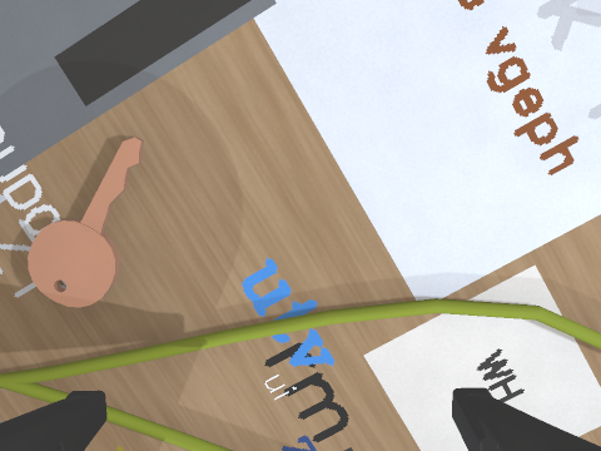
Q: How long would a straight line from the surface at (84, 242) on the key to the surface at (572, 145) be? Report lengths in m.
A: Roughly 0.15 meters.
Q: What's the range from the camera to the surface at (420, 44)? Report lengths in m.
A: Approximately 0.167 meters.
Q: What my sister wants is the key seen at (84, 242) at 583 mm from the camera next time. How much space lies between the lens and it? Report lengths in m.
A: I'd say 0.18 meters.
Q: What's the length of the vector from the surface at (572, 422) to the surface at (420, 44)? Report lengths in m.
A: I'd say 0.129 meters.
